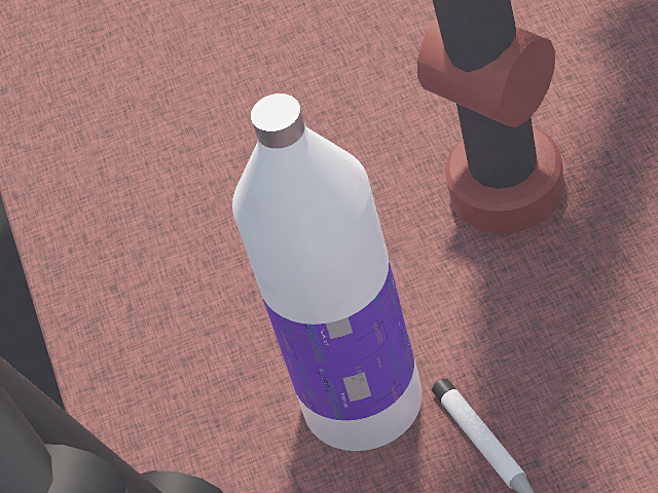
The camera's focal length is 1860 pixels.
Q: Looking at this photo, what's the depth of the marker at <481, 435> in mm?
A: Somewhere near 1294 millimetres.
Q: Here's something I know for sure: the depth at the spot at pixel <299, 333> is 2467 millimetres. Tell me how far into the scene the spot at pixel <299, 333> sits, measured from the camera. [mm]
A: From what you told me, 2467 millimetres.
